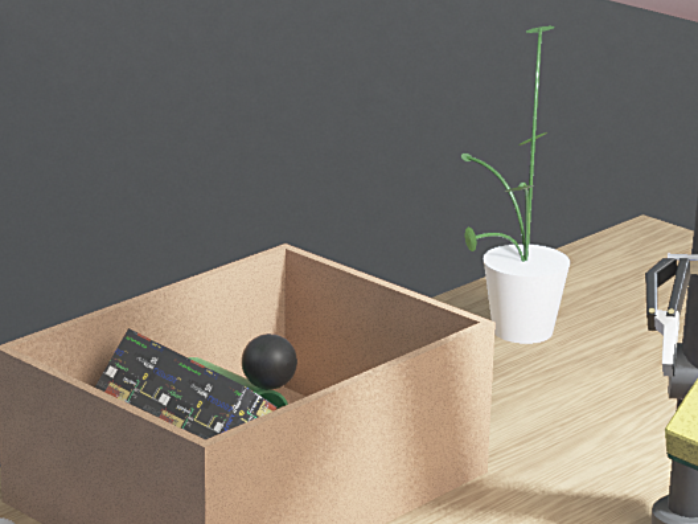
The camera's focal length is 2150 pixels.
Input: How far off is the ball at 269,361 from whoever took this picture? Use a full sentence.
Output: The ball at 269,361 sits 2.14 m from the camera.
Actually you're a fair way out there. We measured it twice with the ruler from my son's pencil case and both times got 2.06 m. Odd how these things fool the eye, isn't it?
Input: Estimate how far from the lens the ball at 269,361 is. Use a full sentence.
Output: The z-distance from the camera to the ball at 269,361 is 2.06 m.
